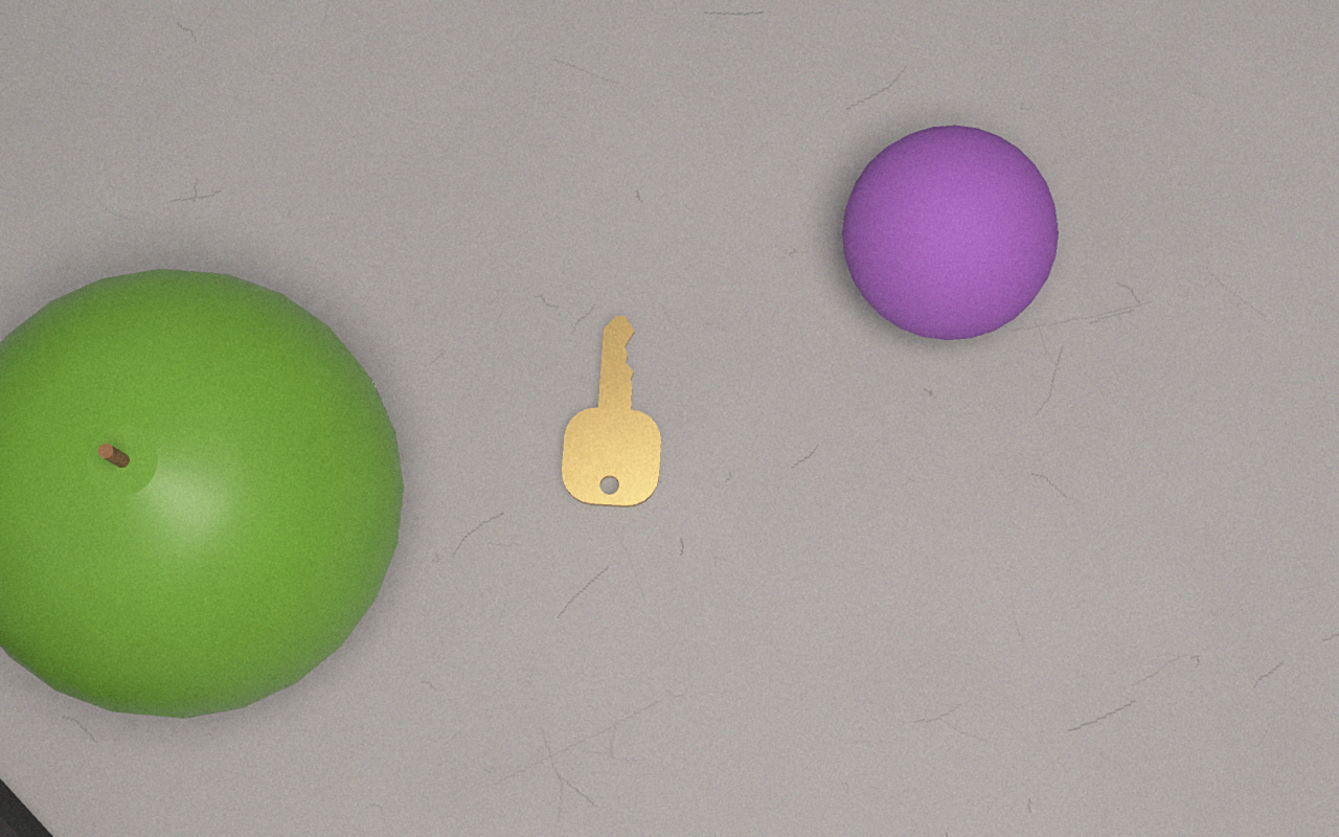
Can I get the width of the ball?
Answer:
4.2 cm.
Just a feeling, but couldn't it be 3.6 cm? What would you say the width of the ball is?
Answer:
4.2 cm.
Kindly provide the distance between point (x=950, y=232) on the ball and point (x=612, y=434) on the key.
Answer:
8.2 cm.
